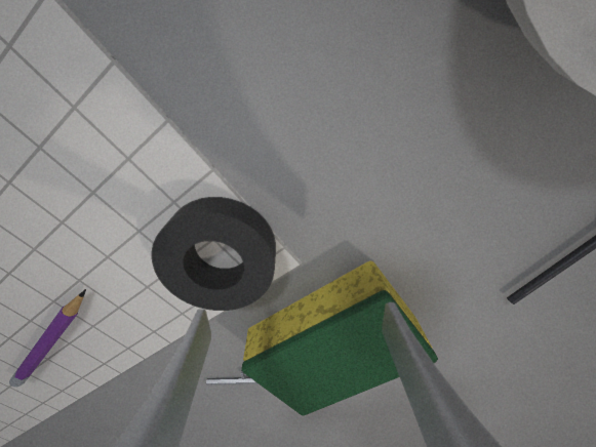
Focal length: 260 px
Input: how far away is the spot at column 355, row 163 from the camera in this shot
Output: 135 mm
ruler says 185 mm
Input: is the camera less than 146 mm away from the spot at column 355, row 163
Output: no
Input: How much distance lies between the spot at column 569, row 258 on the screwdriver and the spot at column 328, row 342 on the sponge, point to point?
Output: 204 mm
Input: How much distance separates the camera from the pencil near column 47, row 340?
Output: 241 mm
